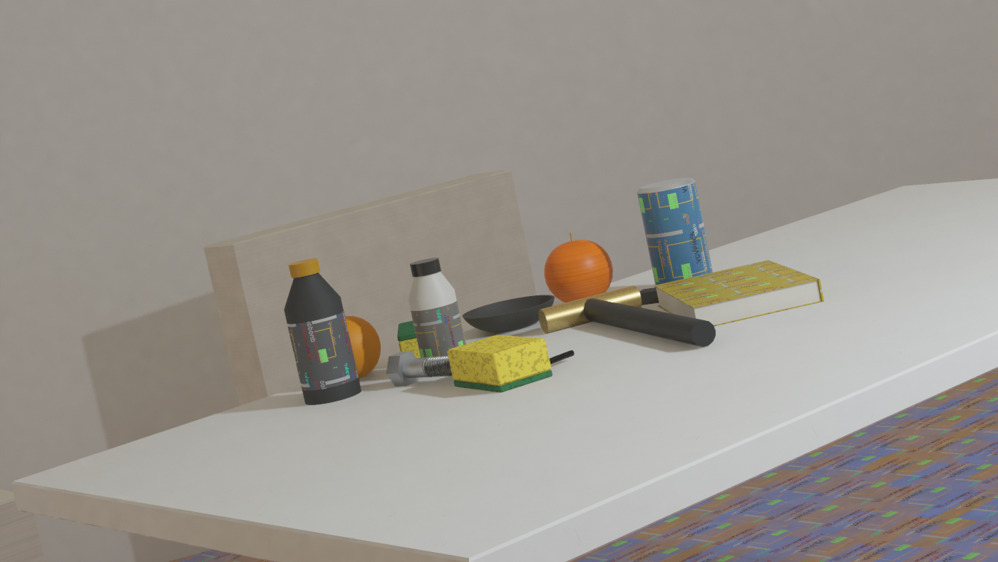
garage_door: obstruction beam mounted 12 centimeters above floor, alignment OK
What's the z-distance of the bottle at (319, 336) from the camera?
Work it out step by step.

Actual size ≈ 5.7 cm
Opposite edges: (290, 337), (347, 324)
Apparent size = √((347 - 290)² + (337 - 324)²) = 58 px
Focal length ≈ 1780 px
Distance from the camera = focal length × actual size / apparent size = 1780 × 5.7 / 58 = 174.9 cm
